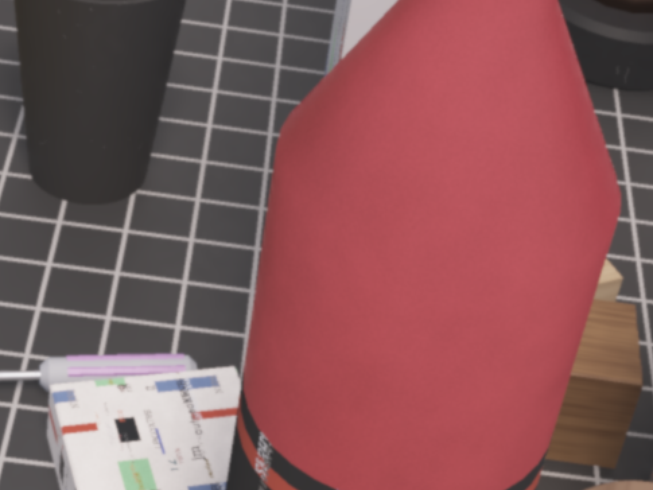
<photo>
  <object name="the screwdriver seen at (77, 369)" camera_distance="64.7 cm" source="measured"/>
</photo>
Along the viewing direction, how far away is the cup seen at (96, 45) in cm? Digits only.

68

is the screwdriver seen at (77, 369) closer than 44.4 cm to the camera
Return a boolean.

false

